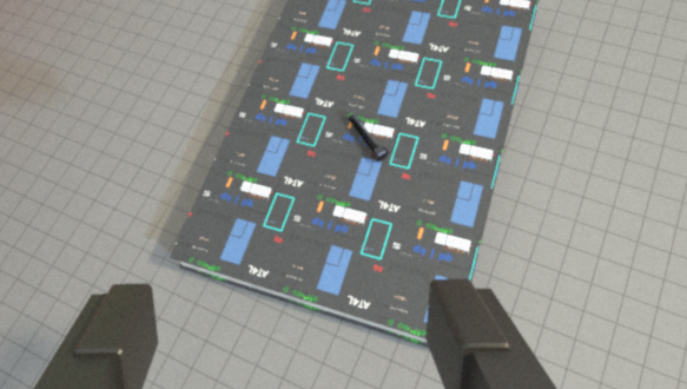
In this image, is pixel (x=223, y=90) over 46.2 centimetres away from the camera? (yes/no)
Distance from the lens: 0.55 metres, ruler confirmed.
Yes
